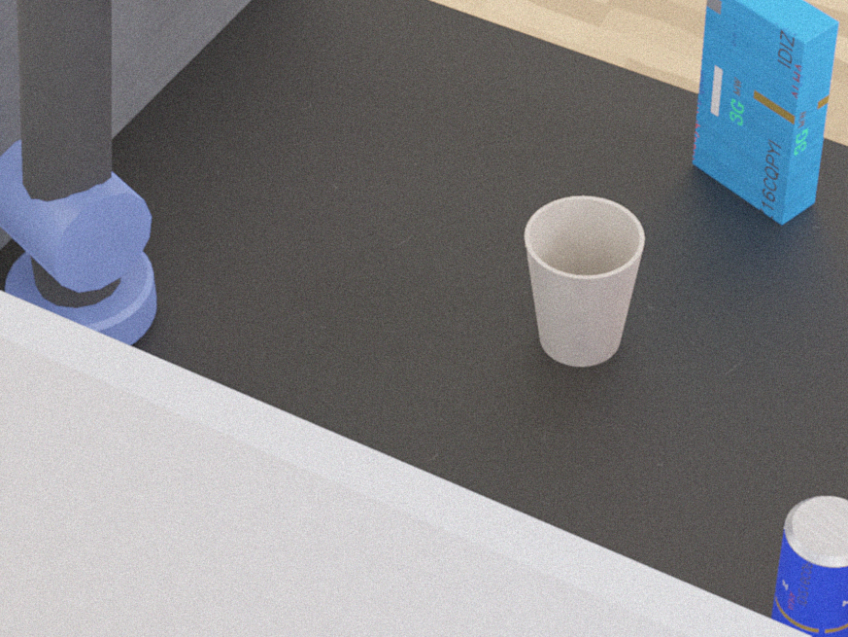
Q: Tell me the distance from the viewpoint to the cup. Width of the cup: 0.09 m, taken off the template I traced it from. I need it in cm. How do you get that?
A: True span ≈ 9.0 cm (as stated)
Edge pixels: (529, 268), (631, 292)
Apparent span = √((631 − 529)² + (292 − 268)²) = 105 px
Focal length ≈ 2390 px
Depth = focal length × true span ÷ apparent span = 2390 × 9.0 ÷ 105 = 204.9 cm
